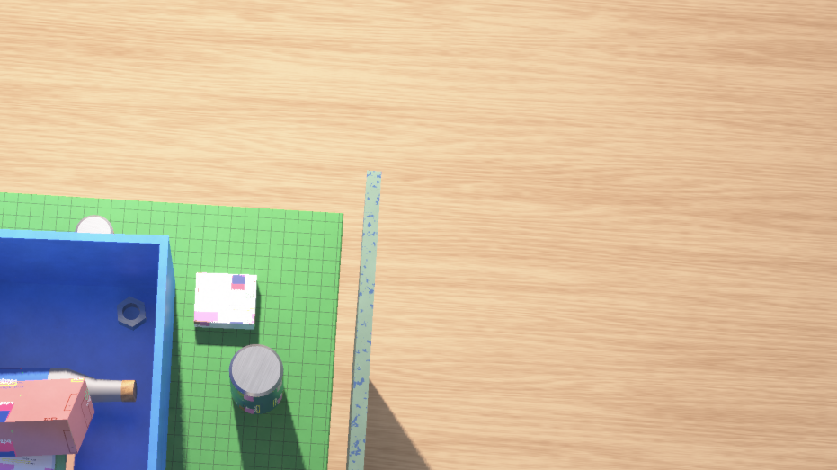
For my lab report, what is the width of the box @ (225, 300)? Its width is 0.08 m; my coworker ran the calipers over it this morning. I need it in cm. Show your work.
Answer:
Real size ≈ 8.0 cm (your figure)
No estimate is needed, so the answer is 8.0 cm.
